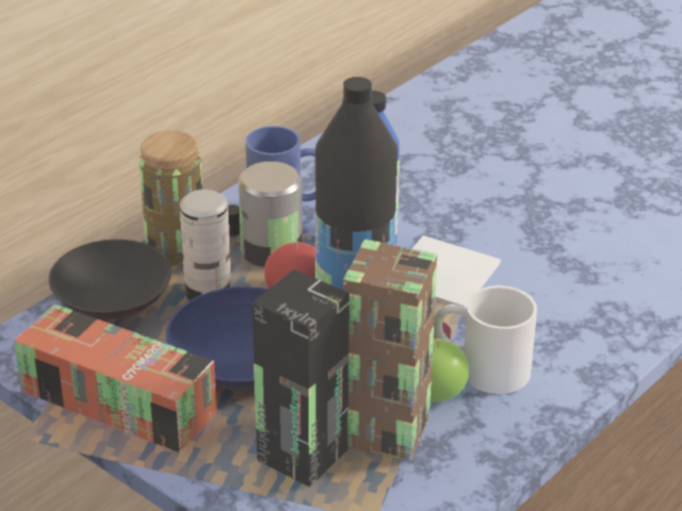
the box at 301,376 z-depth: 1.5 metres
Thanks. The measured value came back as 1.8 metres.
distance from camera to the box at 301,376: 1.8 metres
